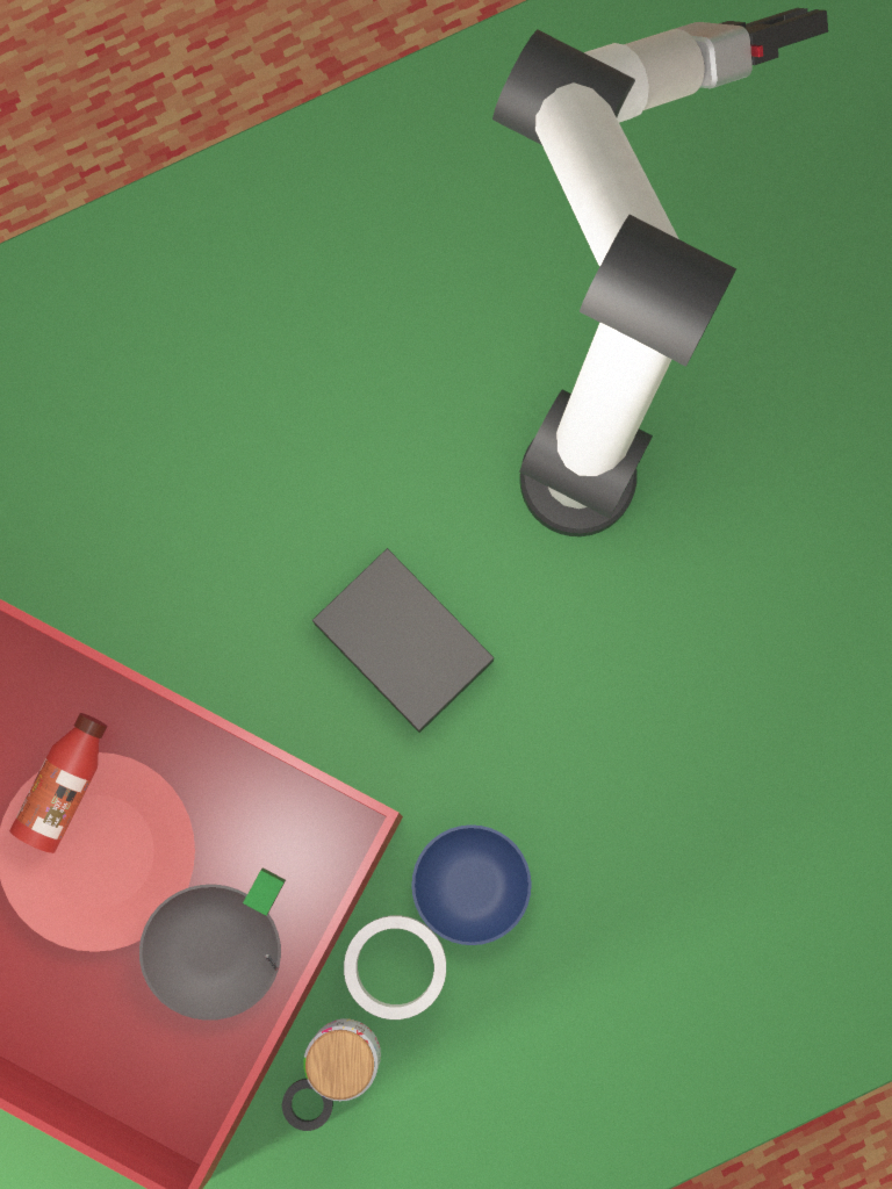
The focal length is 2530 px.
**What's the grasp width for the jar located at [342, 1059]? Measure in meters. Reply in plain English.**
Around 0.07 metres, I'd say.

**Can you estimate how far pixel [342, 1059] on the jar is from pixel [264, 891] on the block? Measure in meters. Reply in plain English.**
Around 0.18 metres, point to point.

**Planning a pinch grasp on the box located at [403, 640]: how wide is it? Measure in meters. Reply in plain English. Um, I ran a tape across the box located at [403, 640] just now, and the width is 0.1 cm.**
I think there's been a mix-up: it looks like 0.1 metres, not 0.1 cm.

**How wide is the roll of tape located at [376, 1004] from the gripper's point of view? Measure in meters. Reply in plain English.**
It measures about 0.1 metres.

